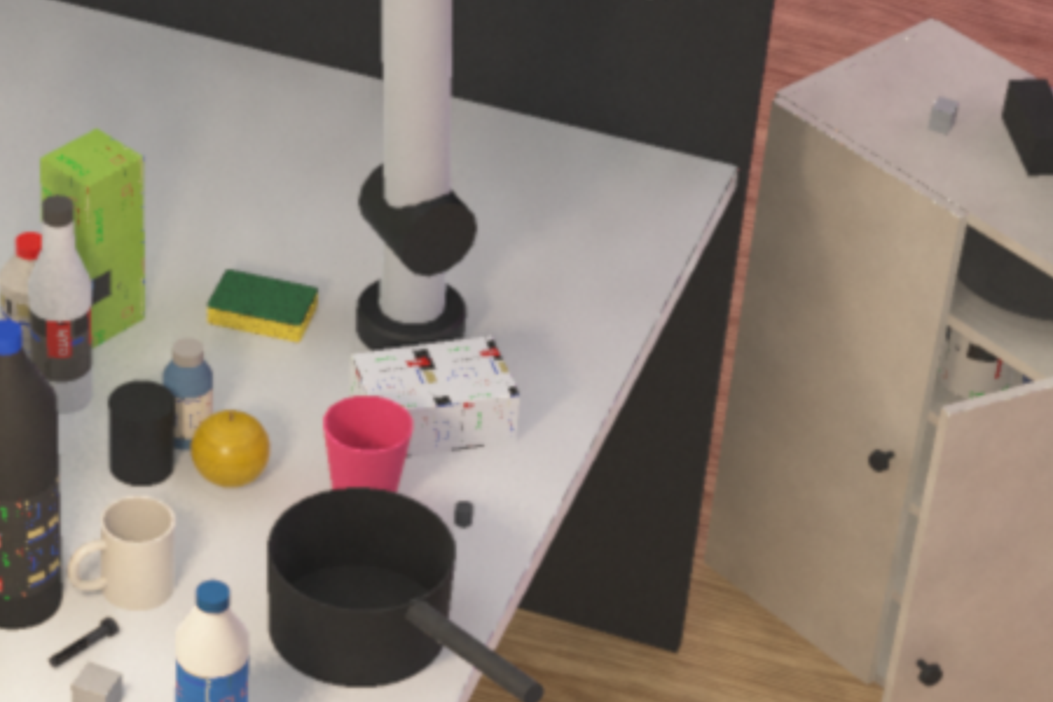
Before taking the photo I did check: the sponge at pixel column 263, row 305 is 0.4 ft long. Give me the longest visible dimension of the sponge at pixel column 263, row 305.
0.4 ft
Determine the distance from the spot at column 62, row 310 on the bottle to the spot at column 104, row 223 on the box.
approx. 0.5 ft
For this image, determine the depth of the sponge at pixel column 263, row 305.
approx. 12.3 ft
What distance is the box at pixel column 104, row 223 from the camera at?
approx. 11.9 ft
